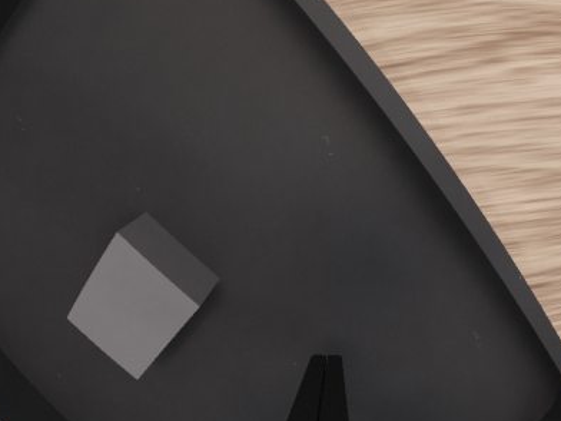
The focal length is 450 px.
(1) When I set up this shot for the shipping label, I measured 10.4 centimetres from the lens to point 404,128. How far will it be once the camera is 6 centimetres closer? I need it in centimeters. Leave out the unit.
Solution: 4.4
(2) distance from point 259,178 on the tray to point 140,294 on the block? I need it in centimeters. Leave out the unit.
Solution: 5.7
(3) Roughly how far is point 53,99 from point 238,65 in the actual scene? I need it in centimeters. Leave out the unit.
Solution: 7.8
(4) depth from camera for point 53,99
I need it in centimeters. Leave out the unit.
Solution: 15.8
